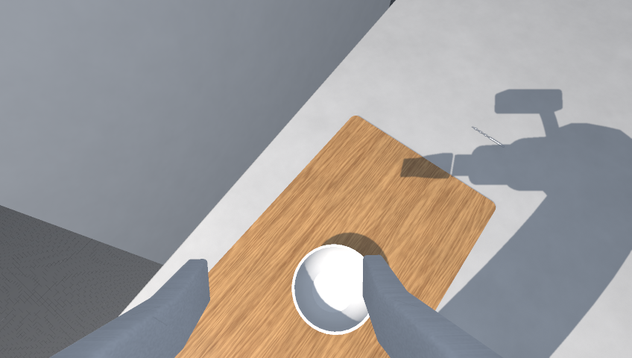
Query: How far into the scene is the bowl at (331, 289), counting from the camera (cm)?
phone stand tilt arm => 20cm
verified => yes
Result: Roughly 37.8 centimeters
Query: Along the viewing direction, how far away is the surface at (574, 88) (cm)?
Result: Roughly 51.5 centimeters
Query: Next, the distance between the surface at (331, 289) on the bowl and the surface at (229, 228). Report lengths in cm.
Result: Roughly 15.6 centimeters
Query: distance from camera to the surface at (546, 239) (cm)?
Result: Roughly 41 centimeters
